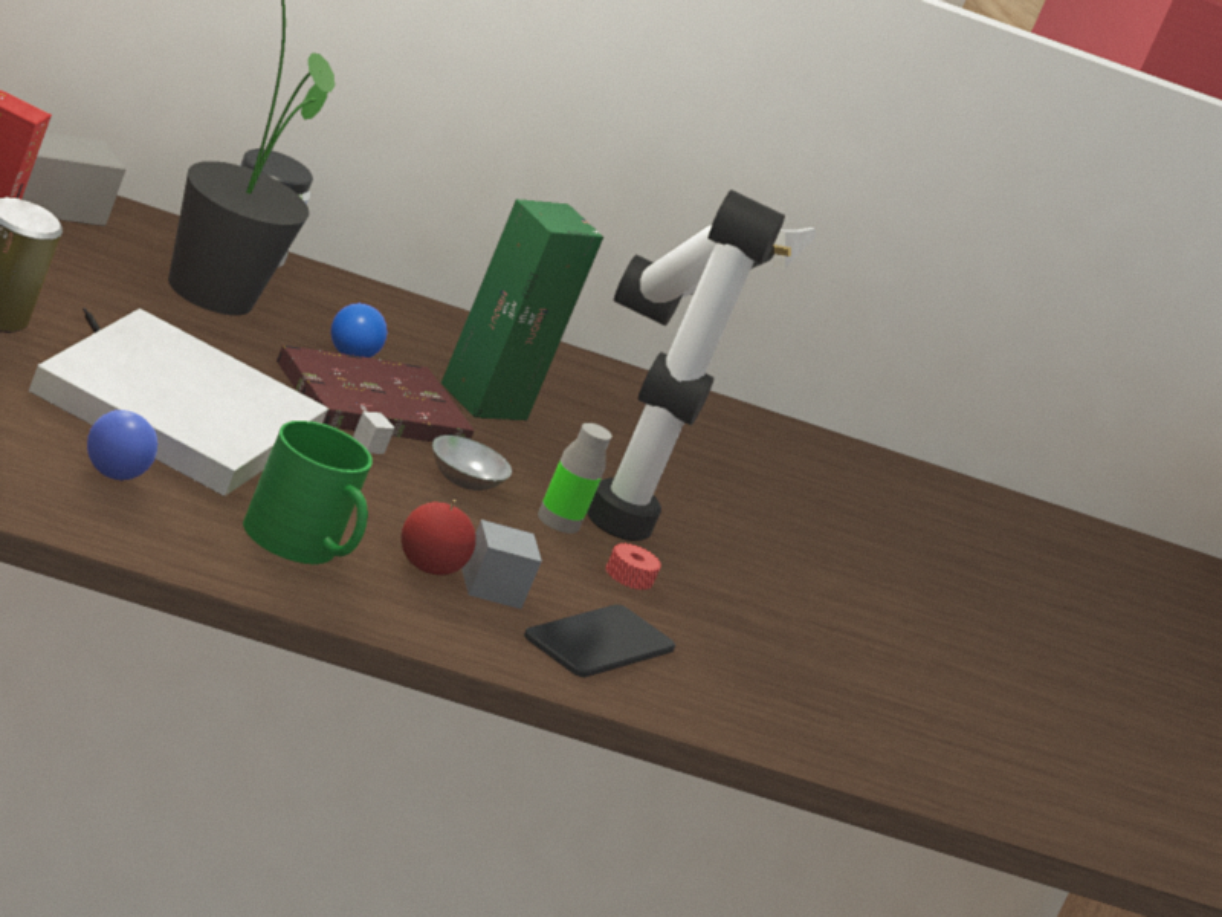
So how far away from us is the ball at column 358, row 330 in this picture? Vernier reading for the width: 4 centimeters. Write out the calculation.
Physical size ~ 4.0 cm, as given
Edge pixels: (330, 330), (385, 330)
Size in pixels = 385 - 330 = 55 px
Focal length ~ 4430 px
Distance from the camera = focal length * physical size / size in pixels = 4430 * 4.0 / 55 = 322.2 cm
